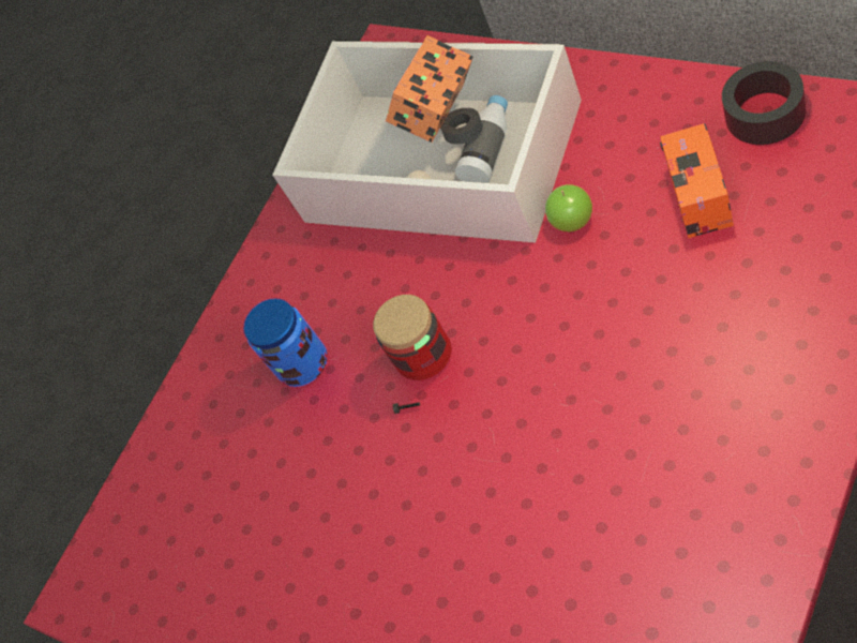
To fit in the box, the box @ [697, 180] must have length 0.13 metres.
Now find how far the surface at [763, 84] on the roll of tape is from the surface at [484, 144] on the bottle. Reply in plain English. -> Straight-line distance, the surface at [484, 144] on the bottle to the surface at [763, 84] on the roll of tape: 0.4 metres.
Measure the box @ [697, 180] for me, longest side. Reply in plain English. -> The true length of the box @ [697, 180], not its pixel size, is 0.14 metres.
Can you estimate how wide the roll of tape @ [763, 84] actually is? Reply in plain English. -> The physical width of the roll of tape @ [763, 84] comes out to 0.11 metres.
